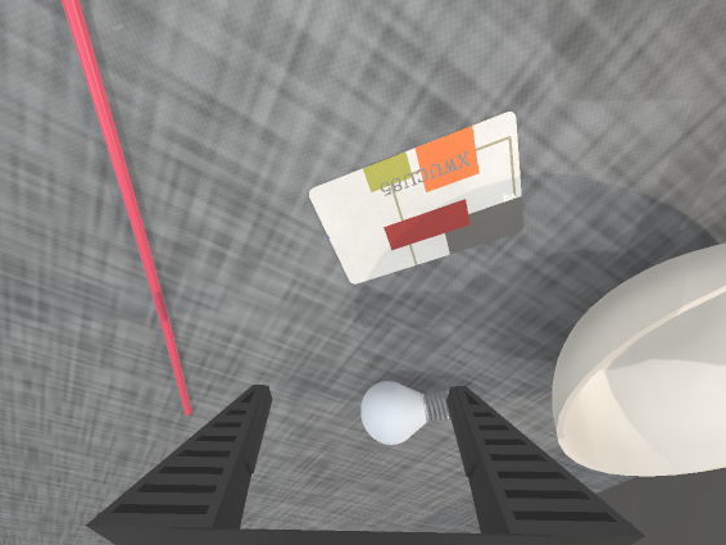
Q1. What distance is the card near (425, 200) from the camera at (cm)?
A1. 12.9

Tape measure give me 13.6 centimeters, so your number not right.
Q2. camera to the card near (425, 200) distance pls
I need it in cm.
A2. 13.6

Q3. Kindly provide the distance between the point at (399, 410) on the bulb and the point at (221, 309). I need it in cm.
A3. 12.2

